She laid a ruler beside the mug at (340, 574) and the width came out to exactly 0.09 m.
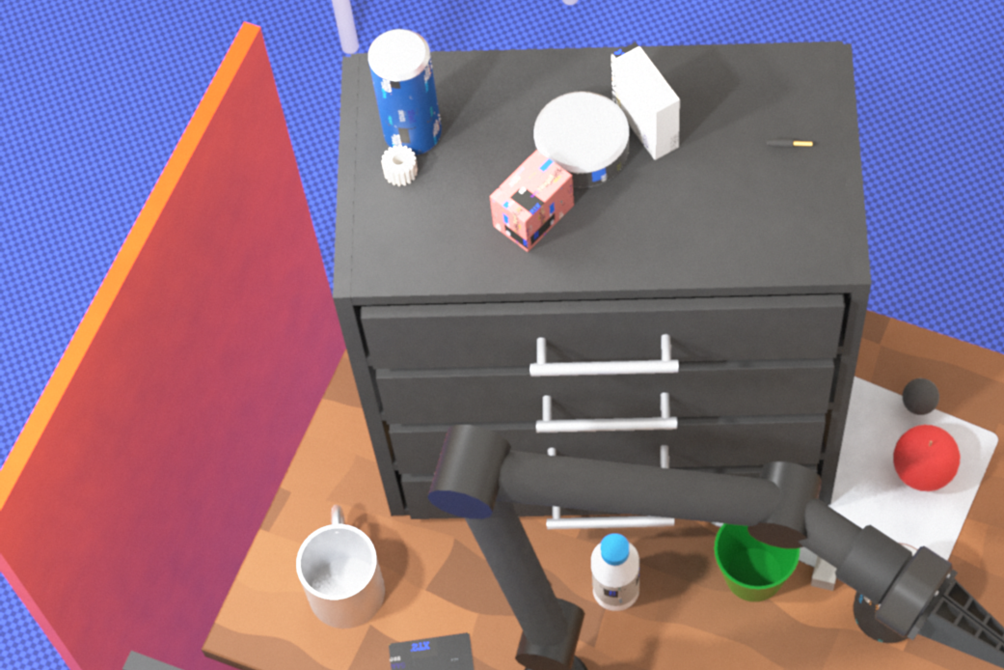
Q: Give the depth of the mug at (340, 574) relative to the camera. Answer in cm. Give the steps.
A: Real span = 9.0 cm (given)
Endpoints: (302, 582), (375, 554)
Span in the image = √((375 − 302)² + (582 − 554)²) = 78 px
Focal length ≈ 2290 px
Depth = focal length × real span / span in the image = 2290 × 9.0 / 78 = 264.2 cm
